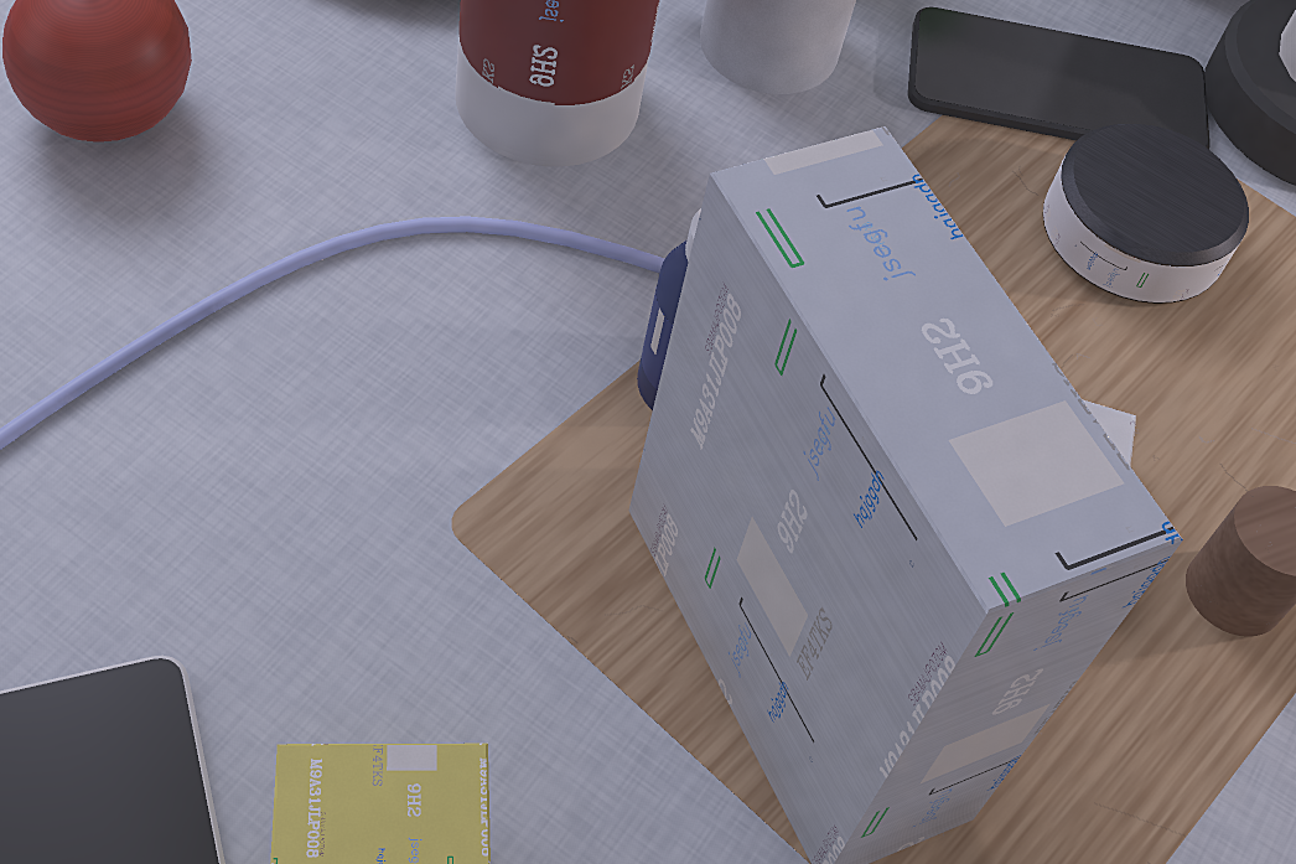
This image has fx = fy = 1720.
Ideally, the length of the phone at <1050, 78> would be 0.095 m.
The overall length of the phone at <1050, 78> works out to 0.147 m.
